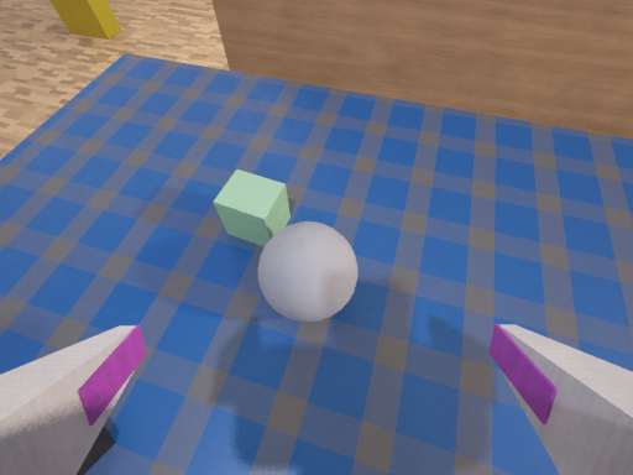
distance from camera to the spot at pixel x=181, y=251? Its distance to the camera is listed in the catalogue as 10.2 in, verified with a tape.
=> 10.2 in
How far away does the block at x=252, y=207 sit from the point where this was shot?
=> 8.9 in
